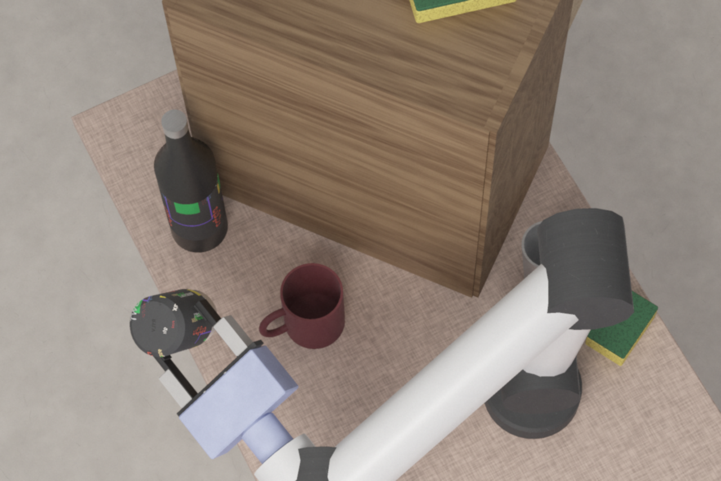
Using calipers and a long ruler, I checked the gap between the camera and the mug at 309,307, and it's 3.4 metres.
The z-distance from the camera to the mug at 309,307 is 3.4 metres.
